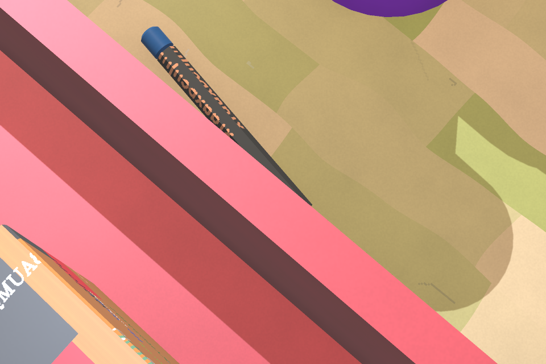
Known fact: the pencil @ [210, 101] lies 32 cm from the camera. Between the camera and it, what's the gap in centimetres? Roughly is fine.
32 cm.
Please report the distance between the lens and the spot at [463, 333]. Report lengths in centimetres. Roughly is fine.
Approximately 31 cm.
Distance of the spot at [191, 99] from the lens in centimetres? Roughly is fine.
Approximately 32 cm.
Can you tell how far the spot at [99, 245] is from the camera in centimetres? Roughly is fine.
Approximately 31 cm.
